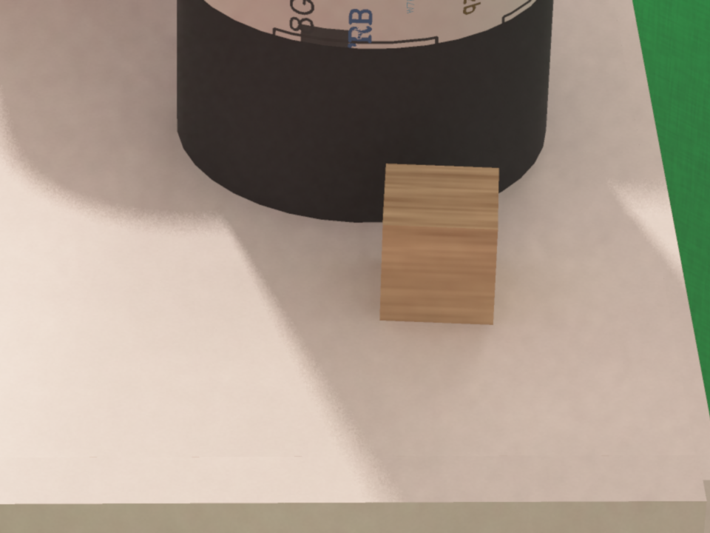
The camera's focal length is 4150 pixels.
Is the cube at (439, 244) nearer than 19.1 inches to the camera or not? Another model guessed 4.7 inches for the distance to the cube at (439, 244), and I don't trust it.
No
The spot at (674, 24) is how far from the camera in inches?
About 57.2 inches
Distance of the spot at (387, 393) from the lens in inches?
About 30.4 inches
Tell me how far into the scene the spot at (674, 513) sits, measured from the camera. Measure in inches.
About 29.4 inches
